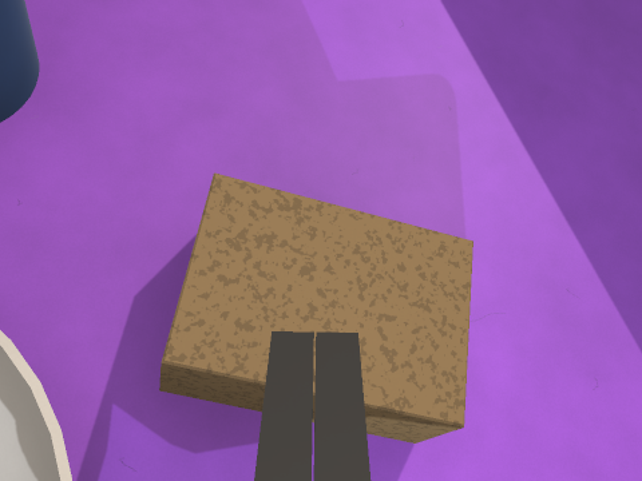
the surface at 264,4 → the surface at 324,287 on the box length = 18 cm
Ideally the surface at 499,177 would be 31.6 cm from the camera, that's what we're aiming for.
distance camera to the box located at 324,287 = 21.9 cm
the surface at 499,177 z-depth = 31.8 cm
